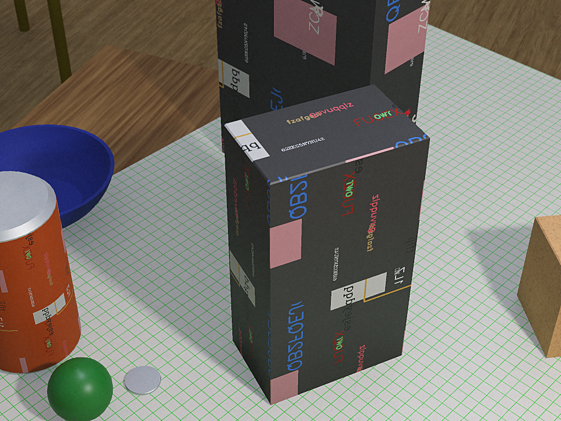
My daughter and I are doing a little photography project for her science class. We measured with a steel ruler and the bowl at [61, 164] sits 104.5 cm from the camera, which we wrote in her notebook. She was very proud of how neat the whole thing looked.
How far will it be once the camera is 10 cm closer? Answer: 94.5 cm
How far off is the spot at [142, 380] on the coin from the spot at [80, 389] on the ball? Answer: 7.8 cm
